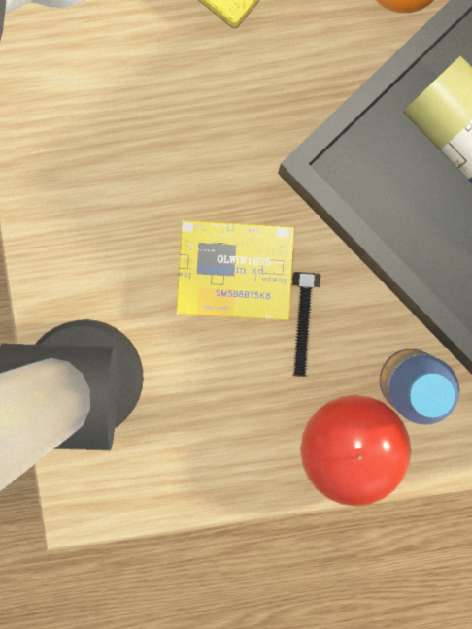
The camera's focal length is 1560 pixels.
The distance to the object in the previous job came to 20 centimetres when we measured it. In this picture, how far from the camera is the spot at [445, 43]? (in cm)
119.8 centimetres
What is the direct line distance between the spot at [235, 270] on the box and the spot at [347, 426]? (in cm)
14.6 centimetres
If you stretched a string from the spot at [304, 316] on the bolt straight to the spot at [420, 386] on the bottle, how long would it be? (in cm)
15.6 centimetres
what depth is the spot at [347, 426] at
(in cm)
113.9 centimetres
